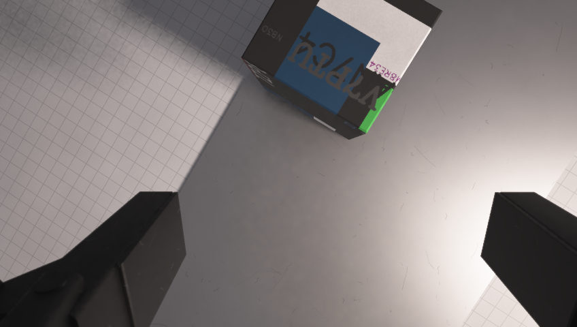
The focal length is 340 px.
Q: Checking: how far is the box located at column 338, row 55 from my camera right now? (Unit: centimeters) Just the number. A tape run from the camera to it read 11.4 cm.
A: 11.4
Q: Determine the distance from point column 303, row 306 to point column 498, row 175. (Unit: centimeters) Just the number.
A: 12
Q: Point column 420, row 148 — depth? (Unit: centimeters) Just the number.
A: 16.9
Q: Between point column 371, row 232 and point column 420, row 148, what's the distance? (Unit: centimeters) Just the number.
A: 4.9
